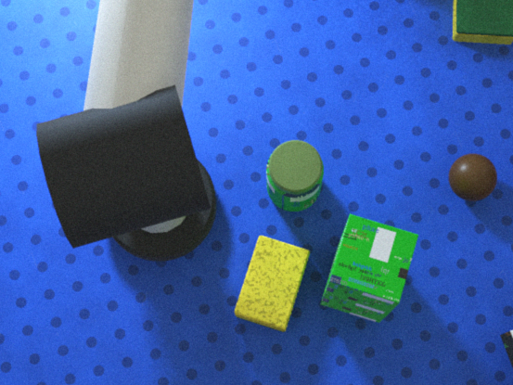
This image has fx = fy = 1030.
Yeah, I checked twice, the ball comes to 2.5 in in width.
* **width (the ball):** 2.5 in
